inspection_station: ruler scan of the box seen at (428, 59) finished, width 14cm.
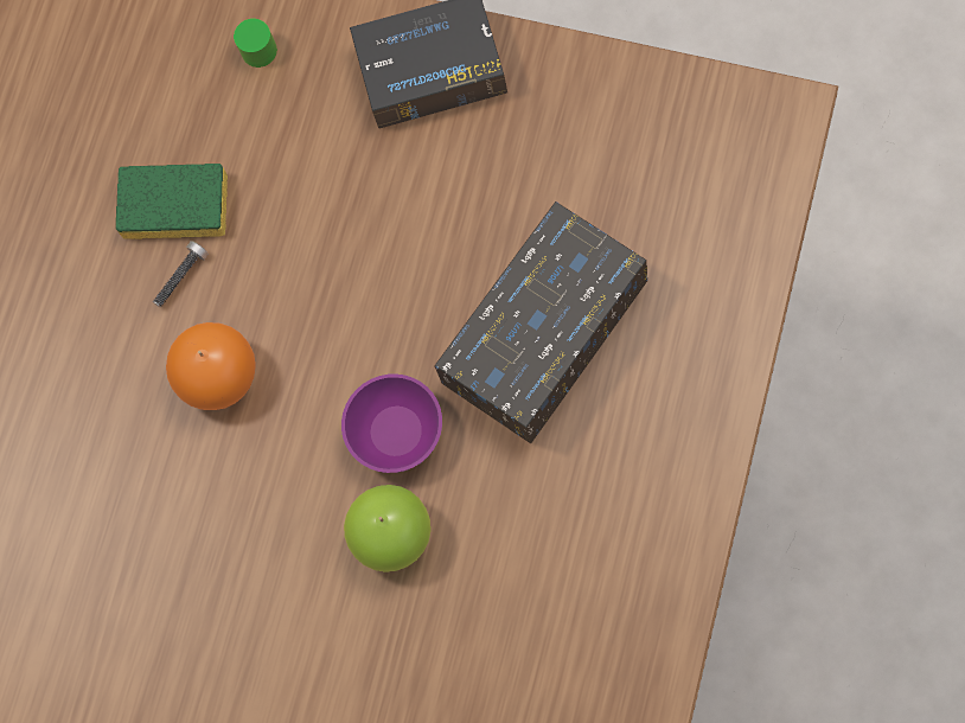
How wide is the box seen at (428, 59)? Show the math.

True span ≈ 14.0 cm (given)
There's nothing to calculate: the width is 14.0 cm.
